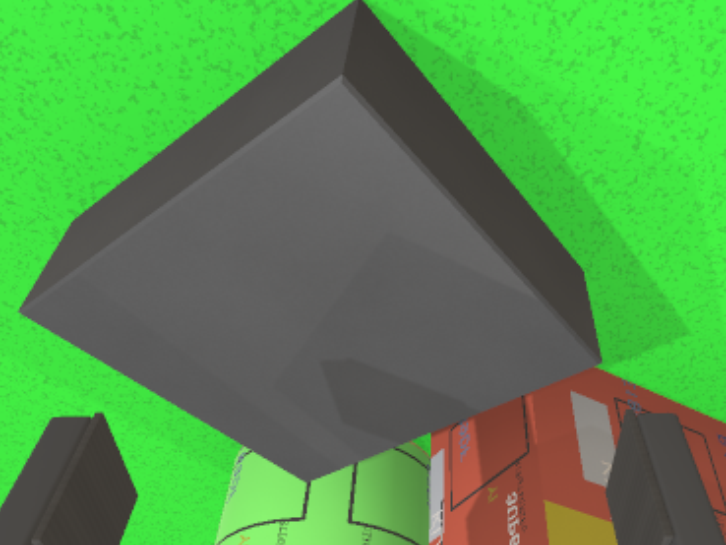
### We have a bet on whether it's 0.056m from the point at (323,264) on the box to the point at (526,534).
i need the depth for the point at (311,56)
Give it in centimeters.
~13 cm.

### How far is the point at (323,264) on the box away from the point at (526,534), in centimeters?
~8.3 cm.

